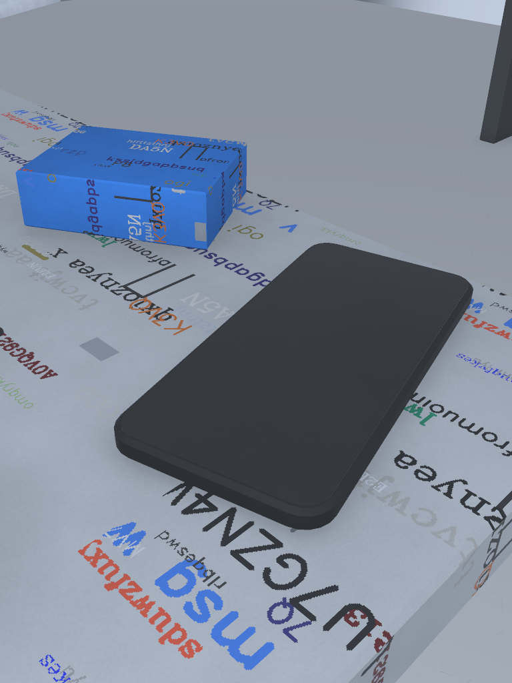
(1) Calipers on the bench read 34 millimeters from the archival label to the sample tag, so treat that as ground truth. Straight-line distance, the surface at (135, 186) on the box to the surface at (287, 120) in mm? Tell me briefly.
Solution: Roughly 2744 millimeters in a straight line.
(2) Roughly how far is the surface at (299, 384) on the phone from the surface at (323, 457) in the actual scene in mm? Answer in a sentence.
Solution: The distance is about 34 millimeters.
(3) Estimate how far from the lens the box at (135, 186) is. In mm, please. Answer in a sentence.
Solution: The depth is 320 millimeters.
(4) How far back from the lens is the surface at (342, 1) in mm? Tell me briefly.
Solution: 5159 millimeters or so.
